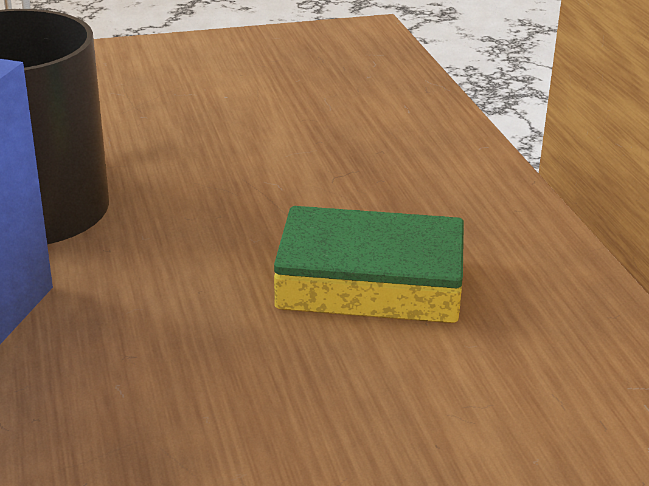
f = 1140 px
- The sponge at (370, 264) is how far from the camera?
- 21.2 in
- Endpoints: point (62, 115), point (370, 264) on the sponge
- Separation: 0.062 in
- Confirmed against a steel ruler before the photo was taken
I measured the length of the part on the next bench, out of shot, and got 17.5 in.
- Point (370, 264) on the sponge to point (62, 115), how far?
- About 6.8 in, going by the photo. Is 0.062 in a typo?
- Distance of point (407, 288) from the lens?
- 21.1 in
